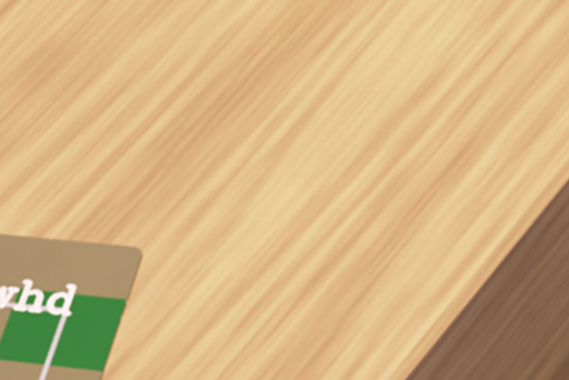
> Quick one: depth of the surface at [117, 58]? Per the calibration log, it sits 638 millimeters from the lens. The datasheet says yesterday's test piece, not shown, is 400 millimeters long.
638 millimeters
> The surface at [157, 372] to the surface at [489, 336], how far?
94 millimeters
